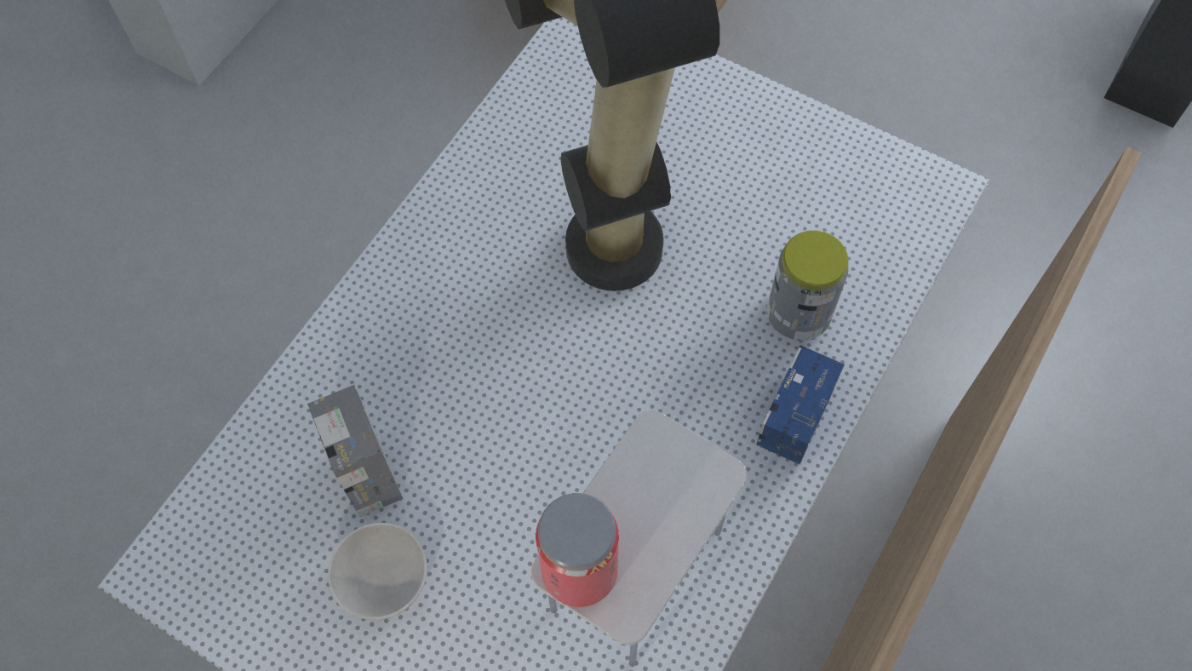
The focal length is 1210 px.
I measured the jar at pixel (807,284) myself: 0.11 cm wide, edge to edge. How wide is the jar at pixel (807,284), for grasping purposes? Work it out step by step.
0.11 cm can't be right, so I'll go by the picture.
Depth ≈ 154.7 cm
Edge pixels: (775, 276), (841, 294)
Apparent span = √((841 − 775)² + (294 − 276)²) = 68 px
True span = depth × apparent span ÷ focal length = 154.7 × 68 ÷ 1210 = 8.7 cm
